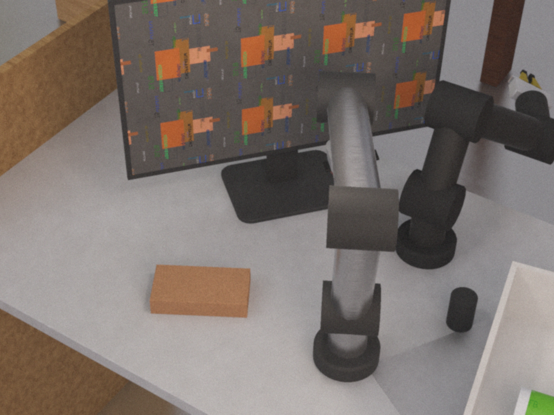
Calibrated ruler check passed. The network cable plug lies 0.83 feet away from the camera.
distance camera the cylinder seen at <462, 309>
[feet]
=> 5 feet.
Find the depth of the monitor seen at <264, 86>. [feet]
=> 6 feet.
